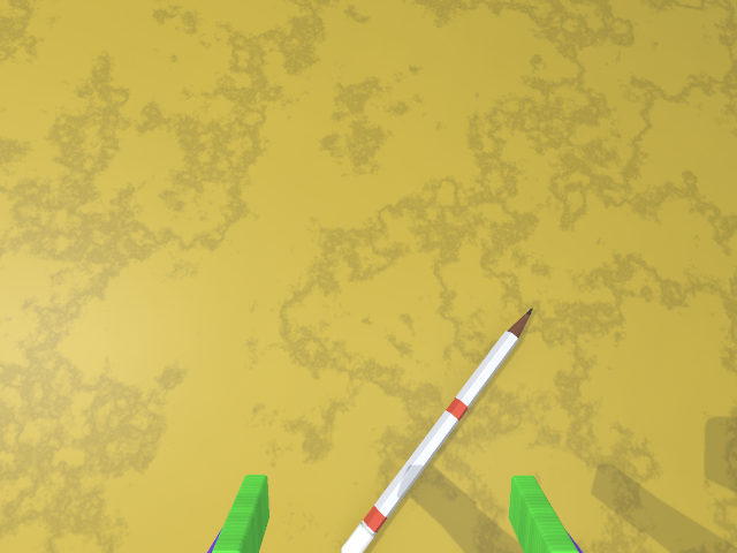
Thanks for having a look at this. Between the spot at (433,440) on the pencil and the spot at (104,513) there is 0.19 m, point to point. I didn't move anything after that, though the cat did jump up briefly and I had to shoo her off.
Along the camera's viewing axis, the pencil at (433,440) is 0.249 m out.
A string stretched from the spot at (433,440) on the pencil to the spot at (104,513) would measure 0.19 m.
